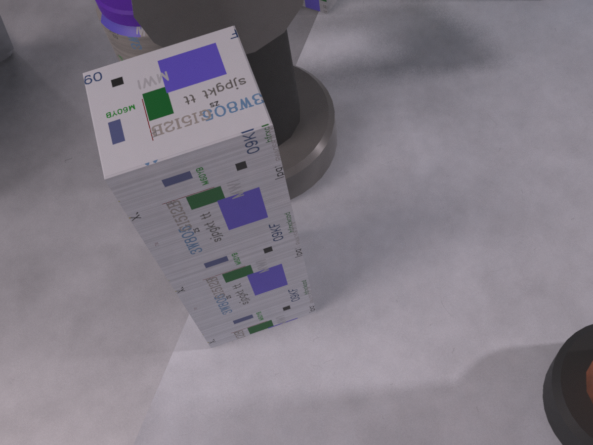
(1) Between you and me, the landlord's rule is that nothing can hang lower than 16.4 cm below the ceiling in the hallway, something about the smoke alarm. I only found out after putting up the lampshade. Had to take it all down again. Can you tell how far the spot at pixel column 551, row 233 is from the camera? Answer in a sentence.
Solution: The spot at pixel column 551, row 233 sits 47 cm from the camera.
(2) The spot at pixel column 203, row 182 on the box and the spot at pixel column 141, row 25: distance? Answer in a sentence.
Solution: In the real scene, the spot at pixel column 203, row 182 on the box and the spot at pixel column 141, row 25 are separated by 10.3 cm, point to point.
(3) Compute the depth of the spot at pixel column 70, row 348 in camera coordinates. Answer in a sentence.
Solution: In camera coordinates, the spot at pixel column 70, row 348 has a depth of 46.9 cm.
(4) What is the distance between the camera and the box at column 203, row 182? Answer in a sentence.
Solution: The box at column 203, row 182 sits 30.7 cm from the camera.
